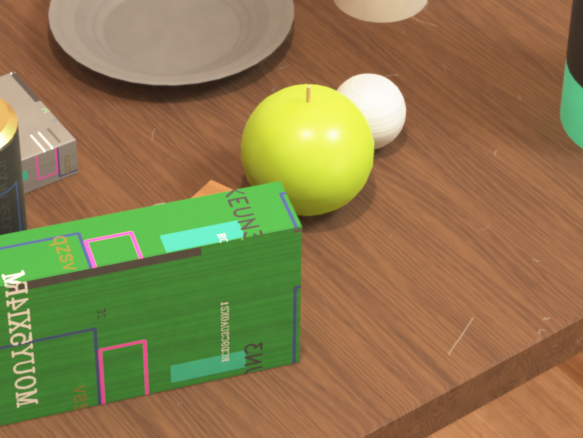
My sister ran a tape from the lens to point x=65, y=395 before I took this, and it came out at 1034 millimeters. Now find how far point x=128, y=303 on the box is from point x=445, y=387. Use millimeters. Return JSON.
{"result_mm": 160}

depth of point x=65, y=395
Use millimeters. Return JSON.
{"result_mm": 1034}

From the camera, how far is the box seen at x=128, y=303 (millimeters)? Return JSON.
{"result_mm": 1009}

